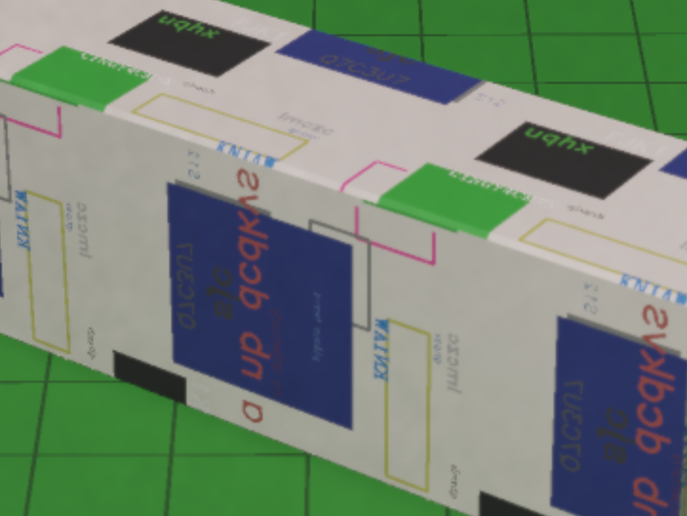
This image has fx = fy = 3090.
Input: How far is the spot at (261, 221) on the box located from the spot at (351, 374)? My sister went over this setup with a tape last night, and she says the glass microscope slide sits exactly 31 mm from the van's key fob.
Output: In the real scene, the spot at (261, 221) on the box and the spot at (351, 374) are separated by 25 mm, point to point.
